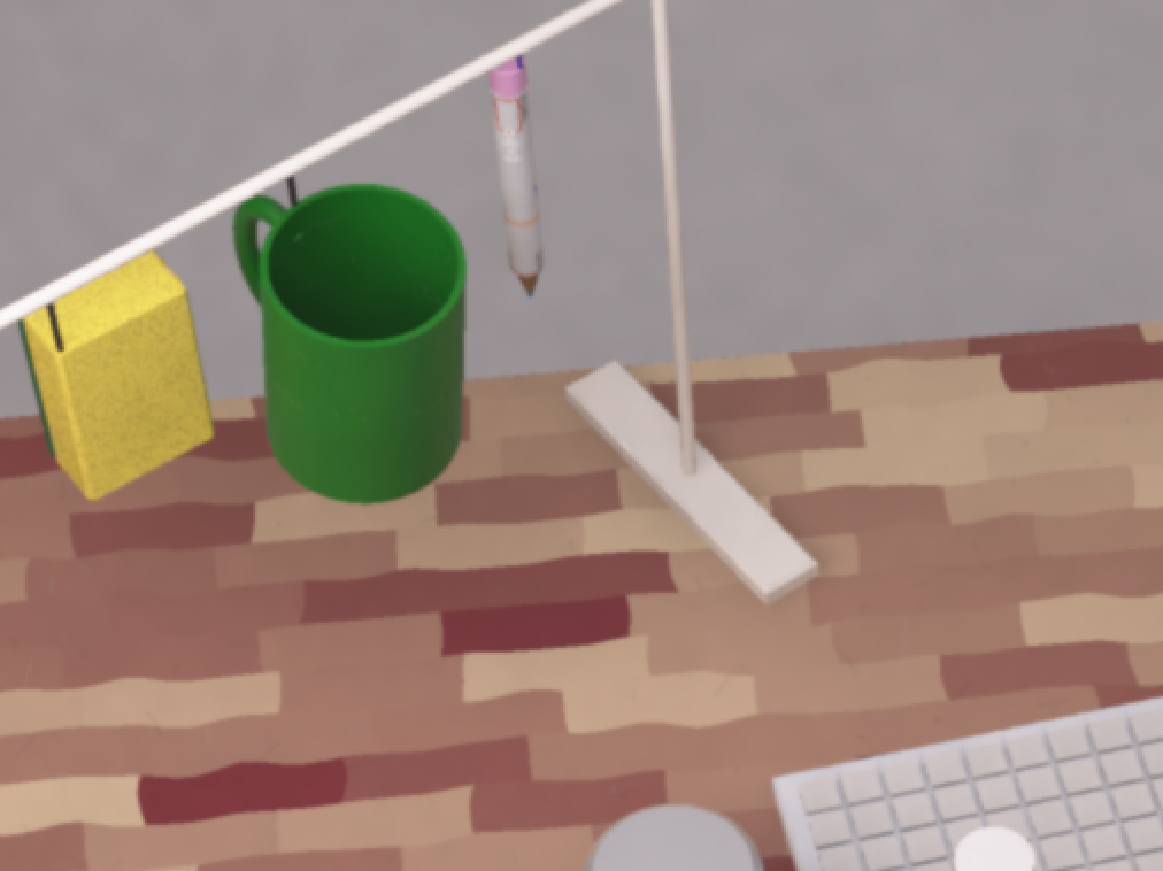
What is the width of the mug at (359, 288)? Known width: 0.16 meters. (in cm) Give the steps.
Actual size ~ 16.0 cm (as stated)
Answer: 16.0 cm
